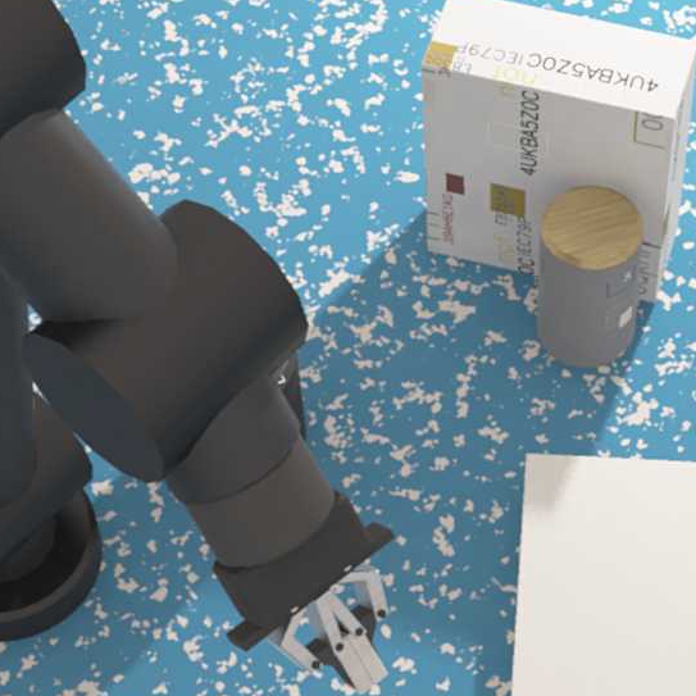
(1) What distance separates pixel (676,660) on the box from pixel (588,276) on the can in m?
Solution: It comes to 0.254 m.
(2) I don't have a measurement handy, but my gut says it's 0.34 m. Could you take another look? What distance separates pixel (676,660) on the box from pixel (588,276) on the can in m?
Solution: The distance is about 0.254 m.
